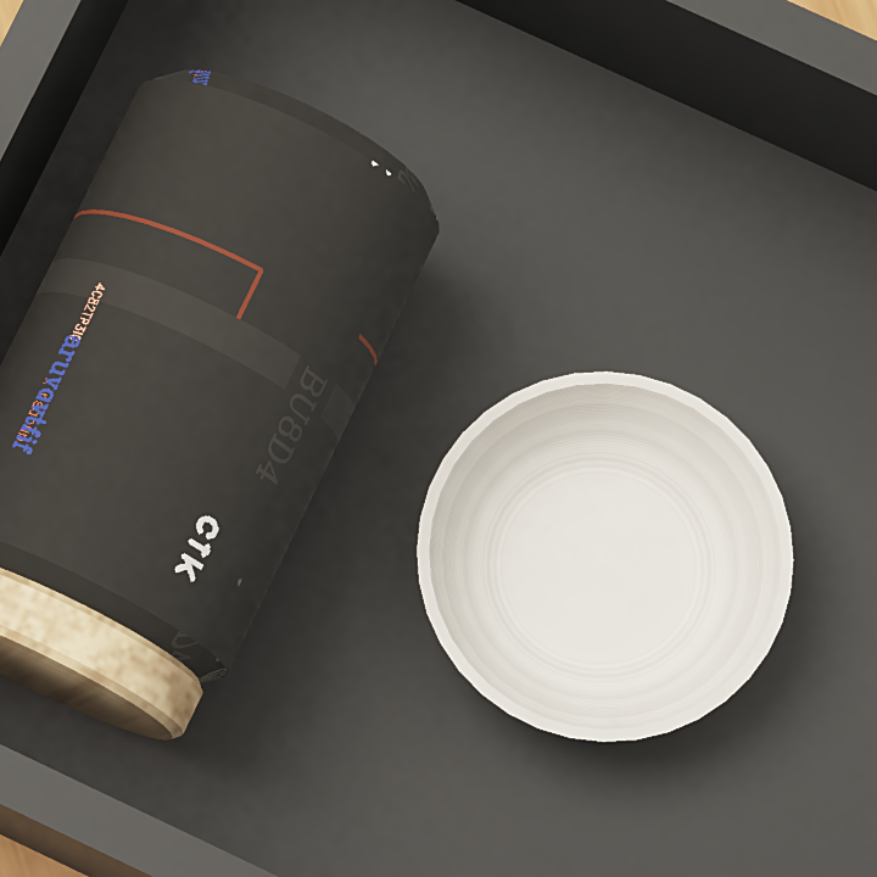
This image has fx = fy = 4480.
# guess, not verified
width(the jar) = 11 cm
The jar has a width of 8.2 cm.
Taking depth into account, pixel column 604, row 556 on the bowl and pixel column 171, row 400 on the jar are 13.7 cm apart.
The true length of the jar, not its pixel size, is 15.9 cm.
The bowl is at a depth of 113.7 cm.
